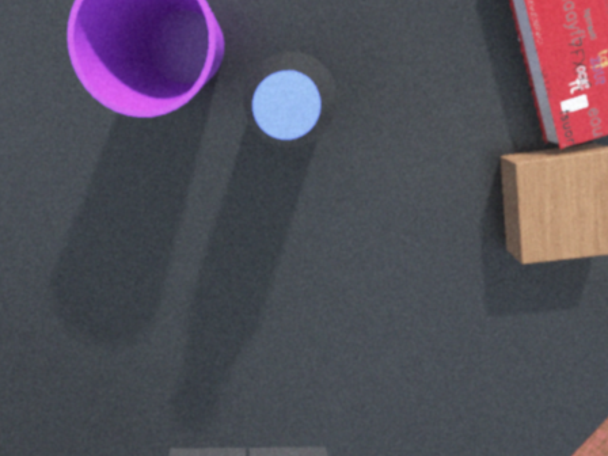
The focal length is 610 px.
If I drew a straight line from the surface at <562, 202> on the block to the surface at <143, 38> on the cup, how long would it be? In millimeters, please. 284 mm
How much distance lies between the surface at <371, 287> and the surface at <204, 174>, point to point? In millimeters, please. 144 mm
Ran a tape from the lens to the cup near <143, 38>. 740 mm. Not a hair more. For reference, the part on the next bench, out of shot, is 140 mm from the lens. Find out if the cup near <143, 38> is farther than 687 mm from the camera yes
